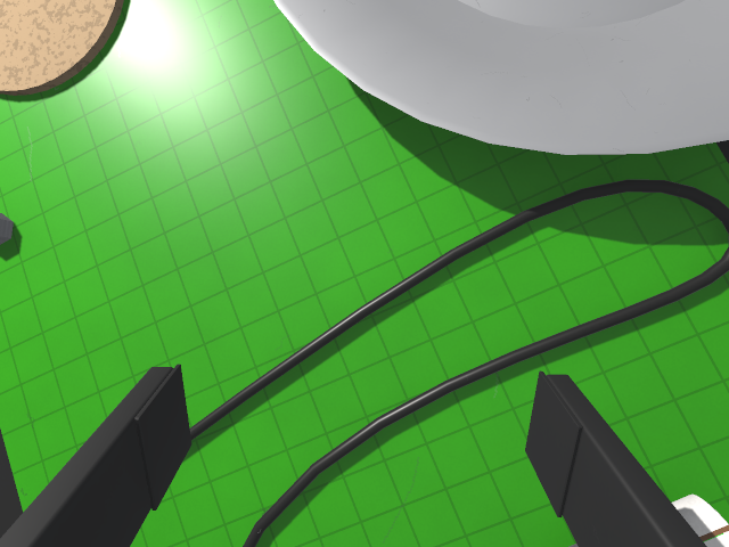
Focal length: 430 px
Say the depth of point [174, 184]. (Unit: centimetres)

Its depth is about 17.9 cm.

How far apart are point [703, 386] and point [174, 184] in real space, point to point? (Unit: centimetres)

My estimate is 21 cm.

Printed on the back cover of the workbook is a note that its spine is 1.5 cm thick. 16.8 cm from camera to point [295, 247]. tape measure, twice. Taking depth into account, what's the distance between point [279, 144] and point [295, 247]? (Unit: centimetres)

It comes to 4.4 cm.

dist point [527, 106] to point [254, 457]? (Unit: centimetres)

Straight line: 15.9 cm.

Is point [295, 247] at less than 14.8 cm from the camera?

No

